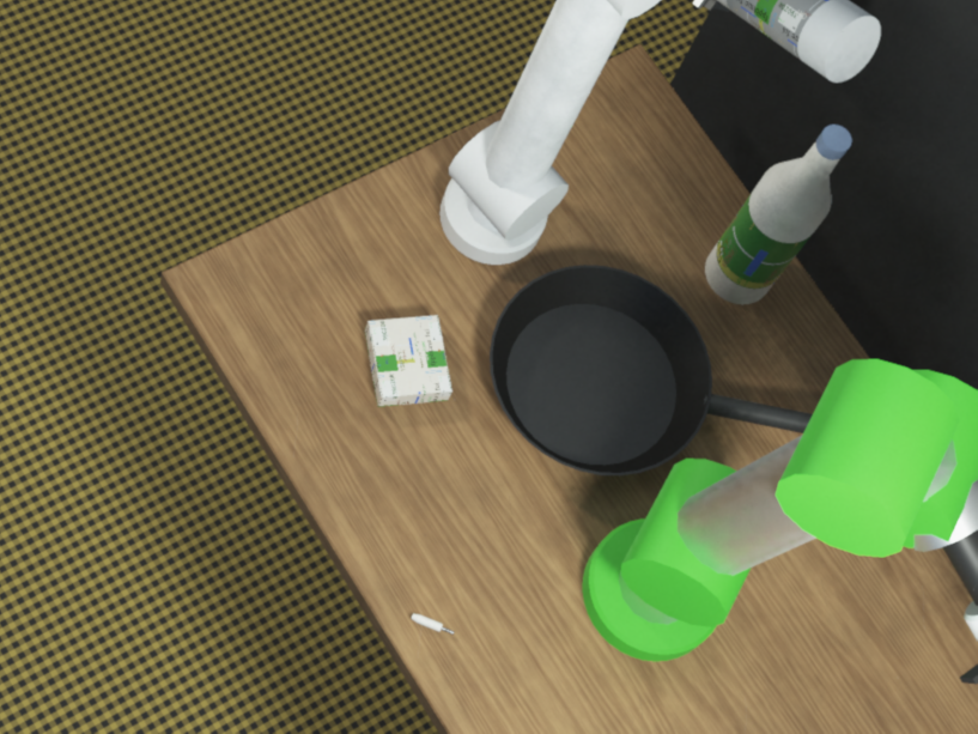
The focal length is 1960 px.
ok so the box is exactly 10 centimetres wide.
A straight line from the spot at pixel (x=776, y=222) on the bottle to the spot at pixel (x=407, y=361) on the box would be 51 centimetres long.
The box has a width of 10 centimetres.
